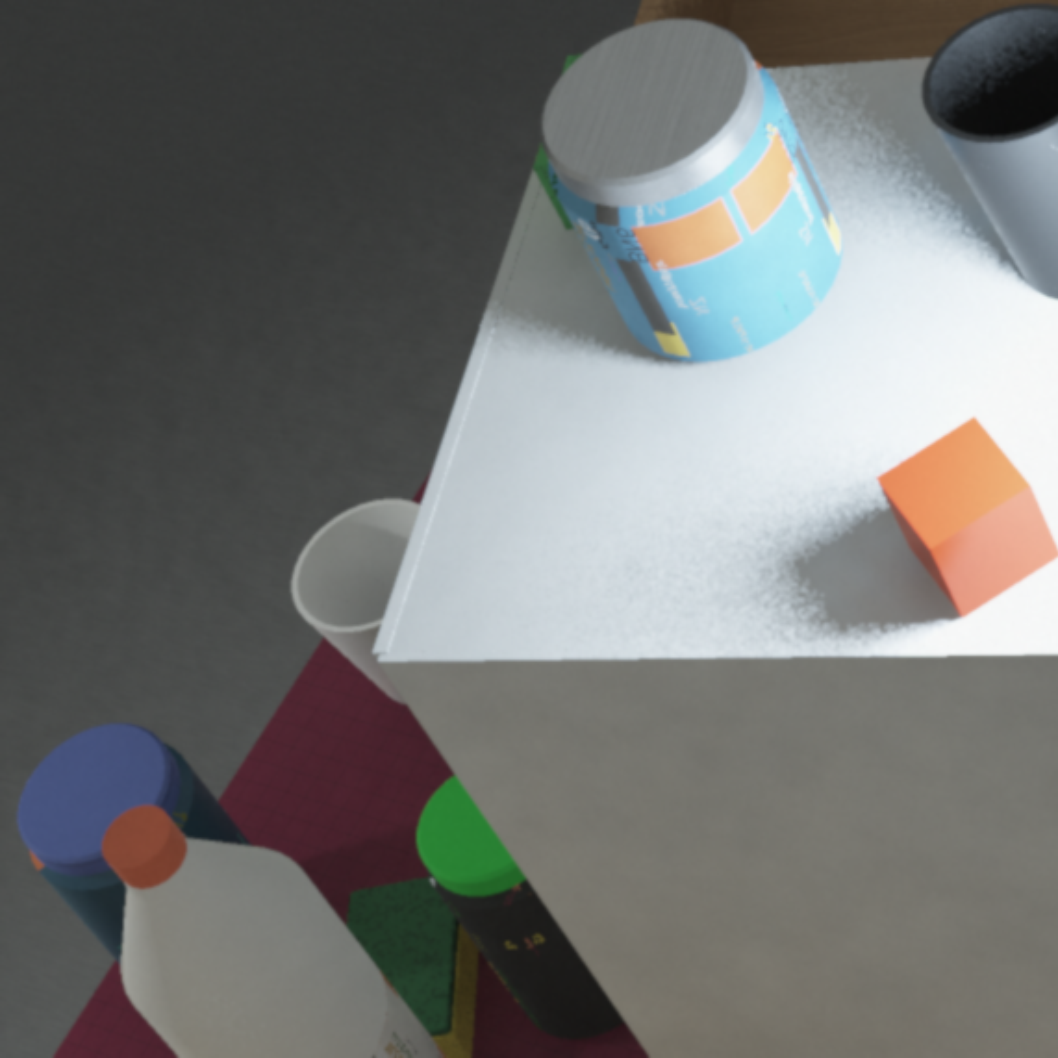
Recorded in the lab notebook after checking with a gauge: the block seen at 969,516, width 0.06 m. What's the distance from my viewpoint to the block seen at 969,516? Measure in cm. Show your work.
Actual size ≈ 6.0 cm, as given
Opposite edges: (914, 551), (1025, 480)
Size in pixels = √((1025 − 914)² + (551 − 480)²) = 132 px
Focal length ≈ 3660 px
Depth = focal length × actual size / size in pixels = 3660 × 6.0 / 132 = 166.4 cm
